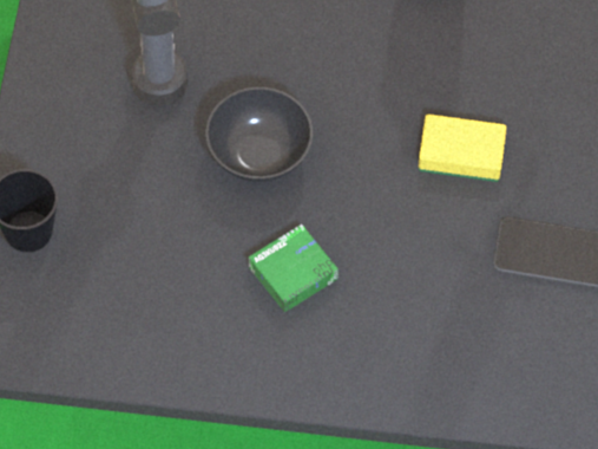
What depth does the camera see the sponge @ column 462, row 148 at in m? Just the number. 3.06
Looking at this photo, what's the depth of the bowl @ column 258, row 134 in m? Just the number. 3.1
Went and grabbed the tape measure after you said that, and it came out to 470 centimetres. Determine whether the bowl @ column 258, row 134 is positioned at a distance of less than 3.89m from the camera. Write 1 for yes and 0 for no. 0
